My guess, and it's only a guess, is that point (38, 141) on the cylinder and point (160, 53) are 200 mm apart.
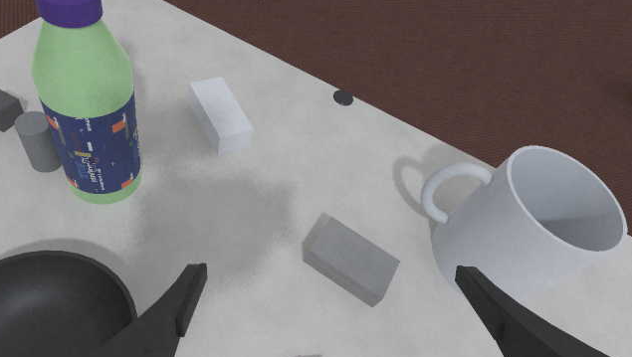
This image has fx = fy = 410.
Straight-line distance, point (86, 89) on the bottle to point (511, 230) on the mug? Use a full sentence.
In the real scene, point (86, 89) on the bottle and point (511, 230) on the mug are separated by 283 mm, point to point.
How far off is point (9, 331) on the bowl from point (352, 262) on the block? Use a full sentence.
Measured in 3D, the distance from point (352, 262) on the block to point (9, 331) on the bowl is 229 mm.
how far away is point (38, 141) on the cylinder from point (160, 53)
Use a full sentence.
Between point (38, 141) on the cylinder and point (160, 53), the distance is 176 mm.
